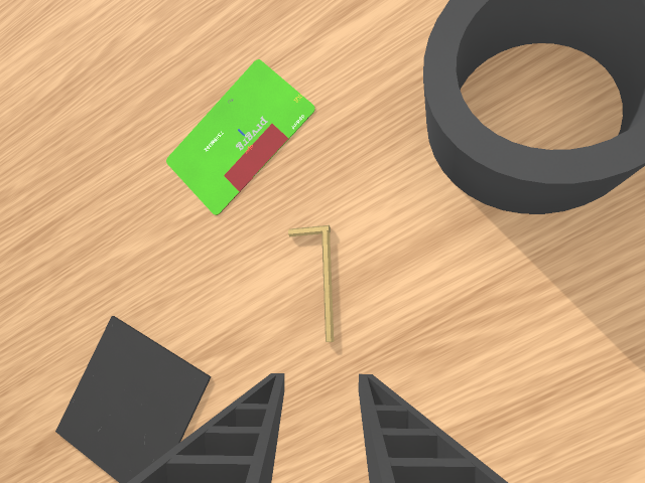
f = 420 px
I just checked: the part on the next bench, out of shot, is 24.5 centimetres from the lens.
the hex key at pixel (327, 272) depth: 21.7 centimetres
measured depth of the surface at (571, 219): 19.3 centimetres
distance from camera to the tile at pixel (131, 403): 23.6 centimetres
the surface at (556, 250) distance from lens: 19.3 centimetres
